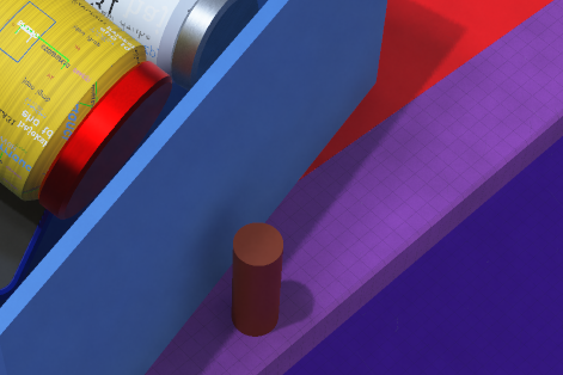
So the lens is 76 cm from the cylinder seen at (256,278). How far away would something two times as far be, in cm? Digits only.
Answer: 152
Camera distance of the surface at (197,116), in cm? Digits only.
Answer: 68
